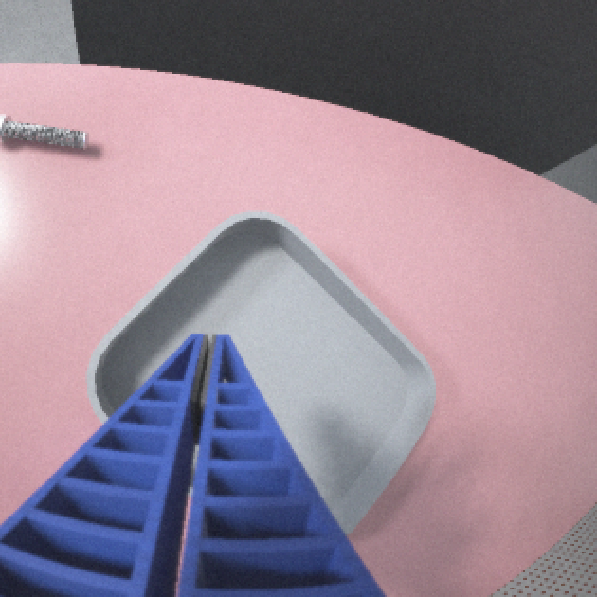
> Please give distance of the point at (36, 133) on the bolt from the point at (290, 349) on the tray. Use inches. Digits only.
9
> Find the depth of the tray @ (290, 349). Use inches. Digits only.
9
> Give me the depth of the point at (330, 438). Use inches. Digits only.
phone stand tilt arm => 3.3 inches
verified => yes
9
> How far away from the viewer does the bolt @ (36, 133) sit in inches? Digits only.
7
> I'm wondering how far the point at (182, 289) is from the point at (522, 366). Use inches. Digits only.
13
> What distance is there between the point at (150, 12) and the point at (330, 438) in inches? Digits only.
23
